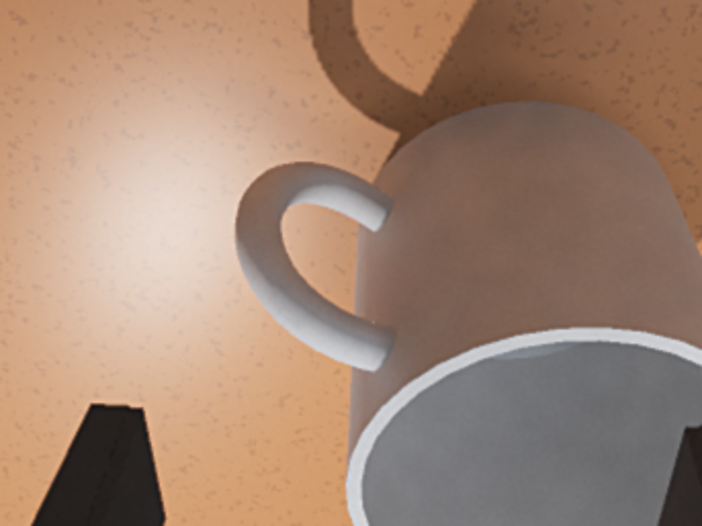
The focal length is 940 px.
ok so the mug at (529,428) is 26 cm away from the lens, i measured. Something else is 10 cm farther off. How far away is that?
36 cm
